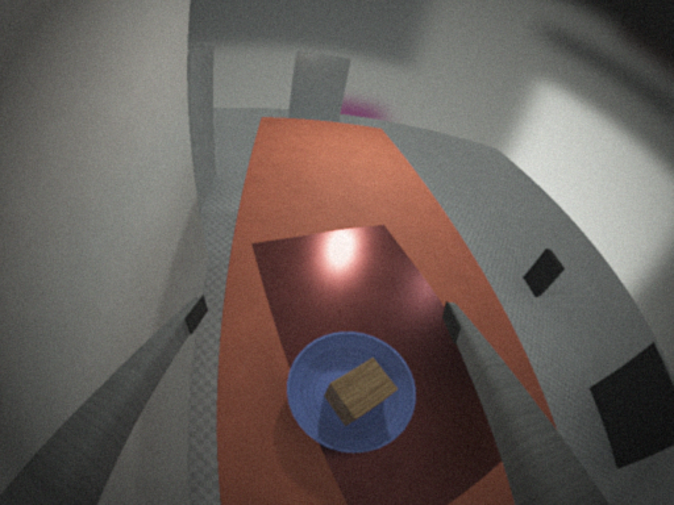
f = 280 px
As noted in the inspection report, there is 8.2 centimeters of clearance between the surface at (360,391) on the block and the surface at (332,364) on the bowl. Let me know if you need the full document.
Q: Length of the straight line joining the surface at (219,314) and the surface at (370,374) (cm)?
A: 124.5
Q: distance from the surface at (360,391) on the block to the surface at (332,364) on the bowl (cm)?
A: 8.2
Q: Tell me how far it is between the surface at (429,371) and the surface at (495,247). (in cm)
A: 229.3
